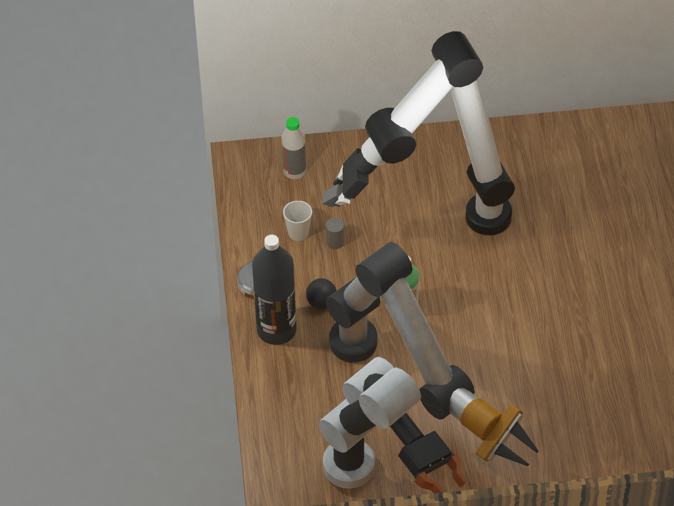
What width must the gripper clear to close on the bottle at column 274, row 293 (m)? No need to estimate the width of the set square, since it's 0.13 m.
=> 0.09
